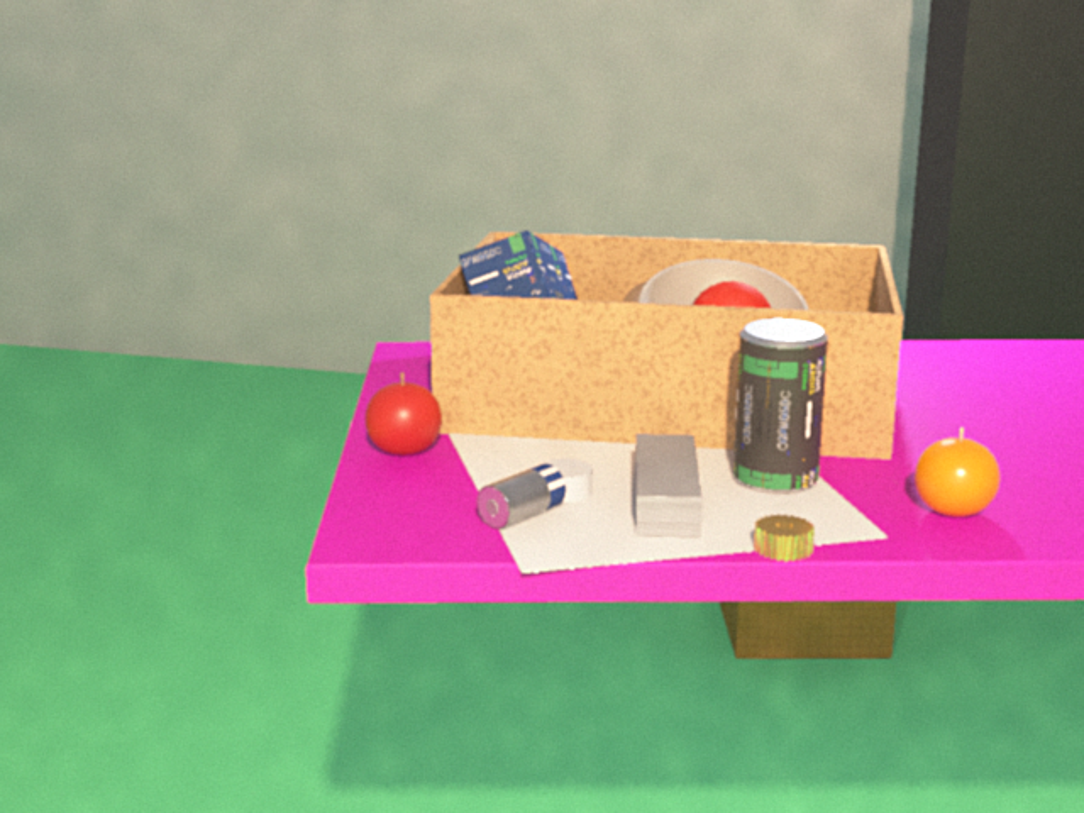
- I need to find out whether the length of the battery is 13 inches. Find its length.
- ~2.6 inches
